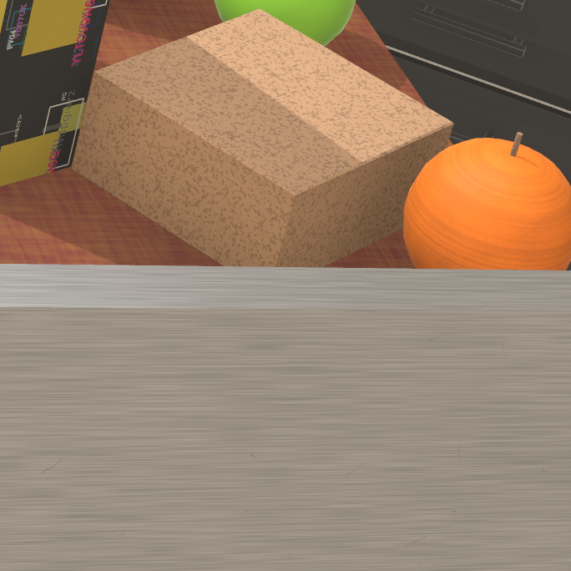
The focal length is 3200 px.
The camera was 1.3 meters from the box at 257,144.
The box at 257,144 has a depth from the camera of 1.3 meters.
